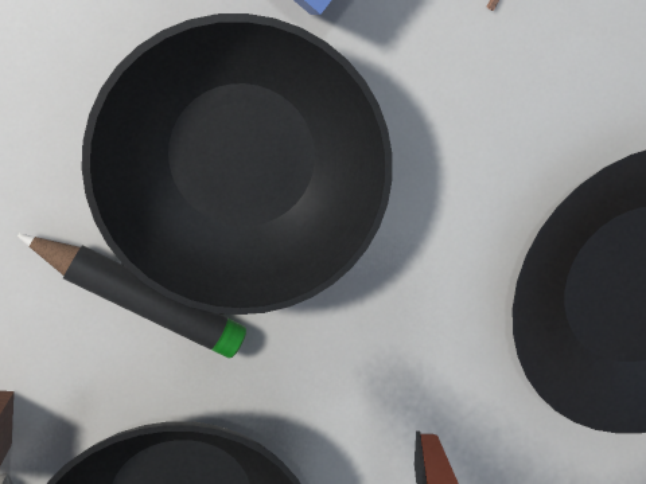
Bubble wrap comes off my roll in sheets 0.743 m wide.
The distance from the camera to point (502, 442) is 0.373 m.
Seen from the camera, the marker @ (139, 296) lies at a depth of 0.307 m.
